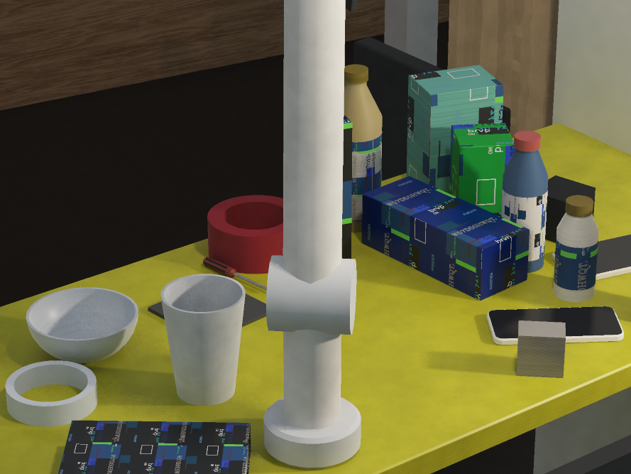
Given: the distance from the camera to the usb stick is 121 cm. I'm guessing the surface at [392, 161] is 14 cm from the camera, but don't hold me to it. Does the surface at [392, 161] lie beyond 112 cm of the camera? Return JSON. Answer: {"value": true}
